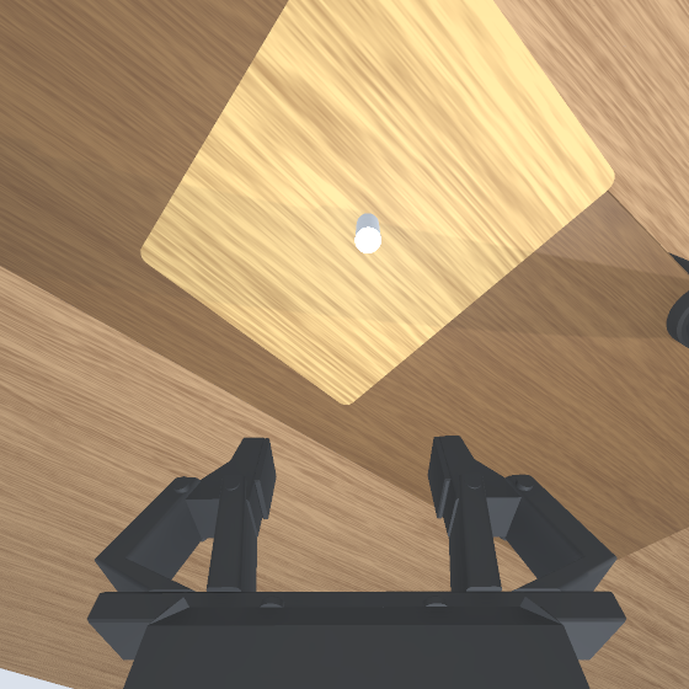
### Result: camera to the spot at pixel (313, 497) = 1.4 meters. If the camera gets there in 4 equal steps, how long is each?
0.35 meters

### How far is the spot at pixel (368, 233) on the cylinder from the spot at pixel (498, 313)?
about 0.191 meters

